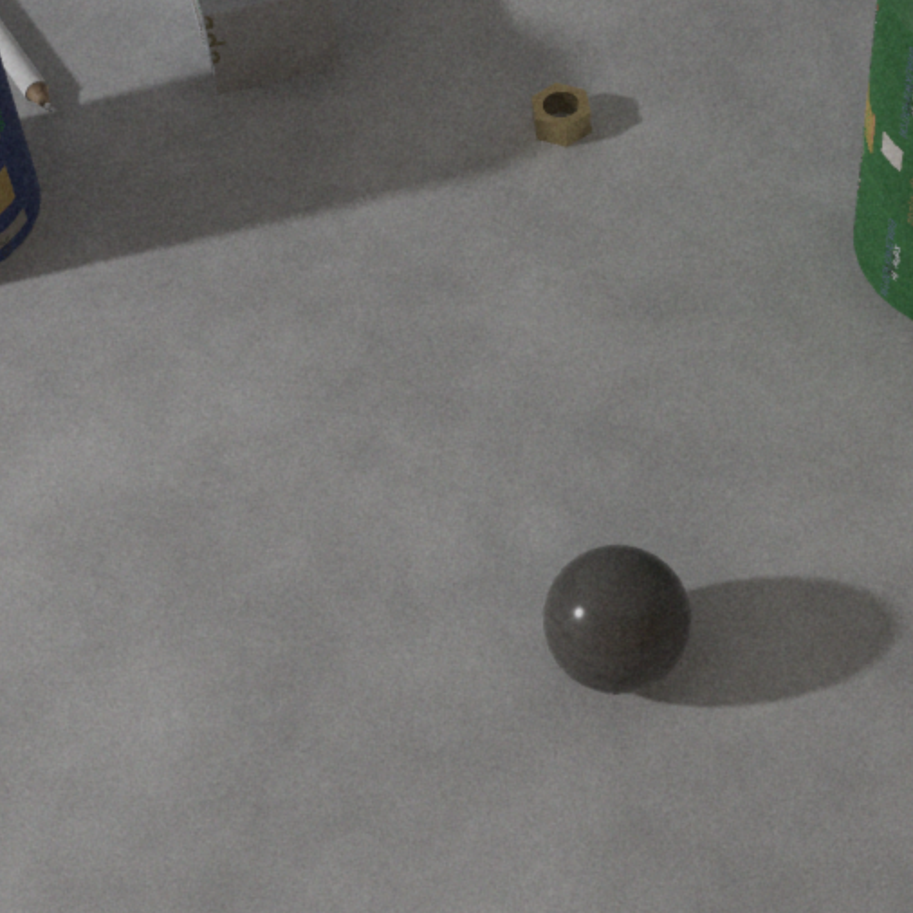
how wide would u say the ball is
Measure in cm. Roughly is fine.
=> 4
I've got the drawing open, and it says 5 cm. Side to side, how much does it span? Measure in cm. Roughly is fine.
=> 5
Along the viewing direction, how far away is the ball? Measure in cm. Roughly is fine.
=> 78
